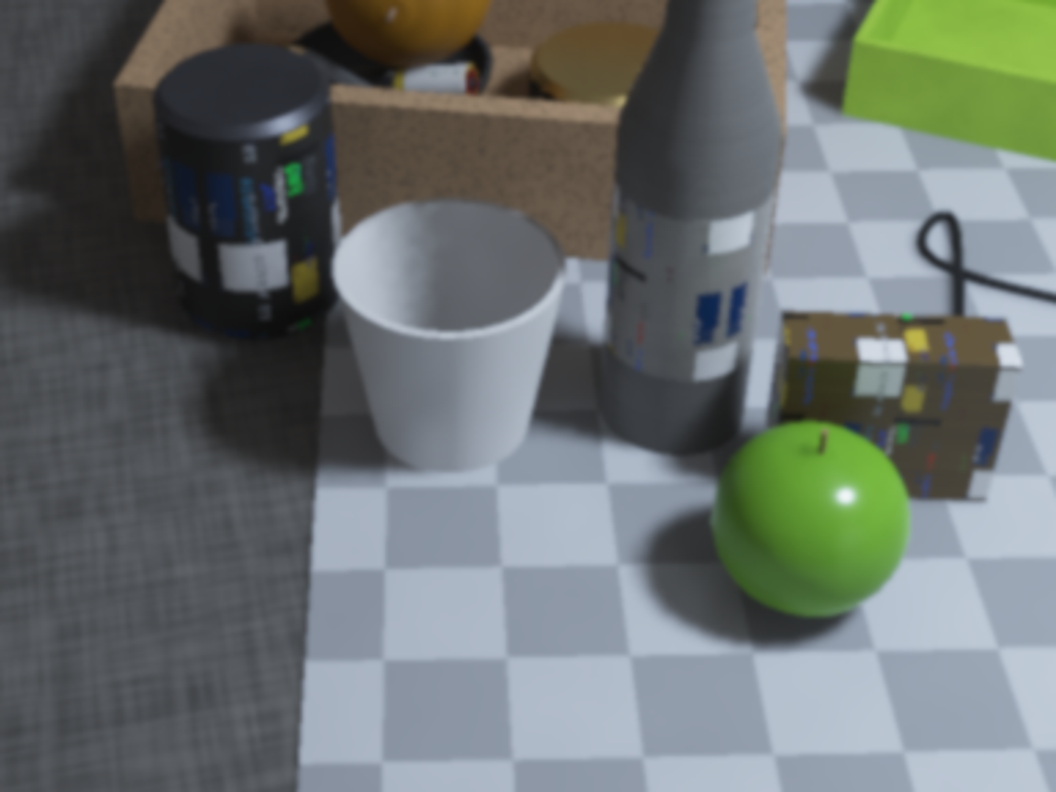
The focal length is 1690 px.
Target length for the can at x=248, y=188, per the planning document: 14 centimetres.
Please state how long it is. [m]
That's around 0.125 meters.
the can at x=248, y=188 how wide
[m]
It's about 0.071 meters across.
